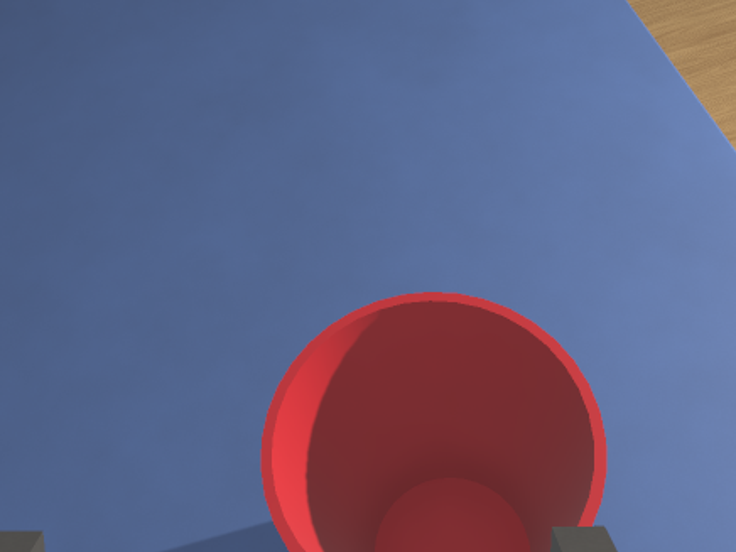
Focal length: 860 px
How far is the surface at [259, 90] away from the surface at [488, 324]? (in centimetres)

26.3 centimeters

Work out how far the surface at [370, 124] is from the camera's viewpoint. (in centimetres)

44.1 centimeters

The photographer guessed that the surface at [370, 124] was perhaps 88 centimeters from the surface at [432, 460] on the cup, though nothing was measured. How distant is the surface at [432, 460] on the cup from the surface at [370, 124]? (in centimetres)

19 centimeters

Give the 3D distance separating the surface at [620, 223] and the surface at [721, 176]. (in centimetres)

5.3 centimeters

